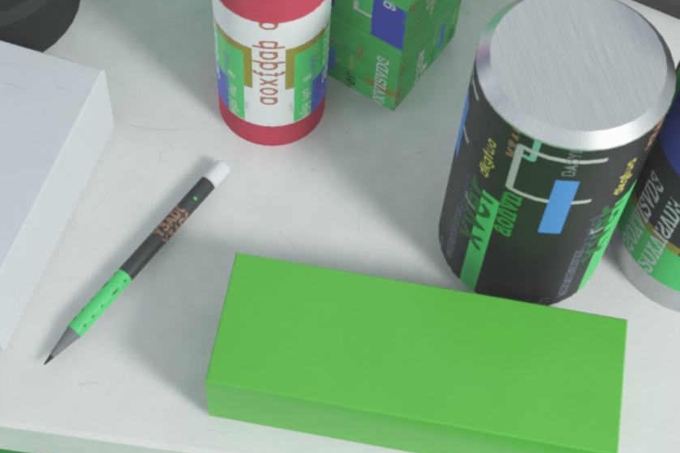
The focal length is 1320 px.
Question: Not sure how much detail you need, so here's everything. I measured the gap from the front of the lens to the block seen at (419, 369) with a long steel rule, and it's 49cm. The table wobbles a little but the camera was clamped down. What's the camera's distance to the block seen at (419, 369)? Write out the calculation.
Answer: Distance from the camera = 49.0 cm (as stated)
No estimate is needed, so the answer is 49.0 cm.
